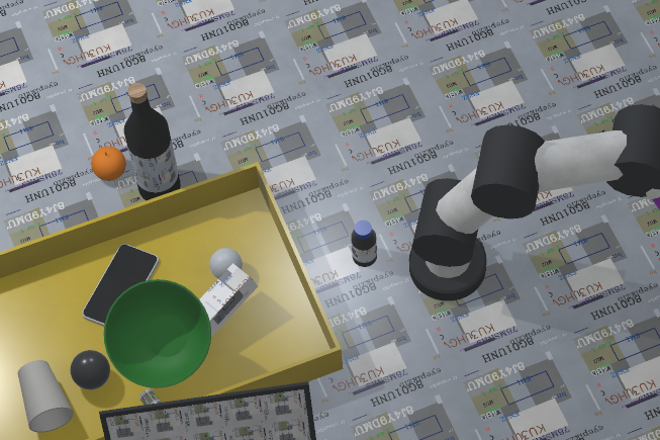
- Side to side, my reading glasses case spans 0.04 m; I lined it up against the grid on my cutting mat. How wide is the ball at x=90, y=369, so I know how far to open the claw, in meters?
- 0.07 m.
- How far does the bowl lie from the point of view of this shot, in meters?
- 3.23 m.
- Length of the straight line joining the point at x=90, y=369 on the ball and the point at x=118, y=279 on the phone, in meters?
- 0.21 m.
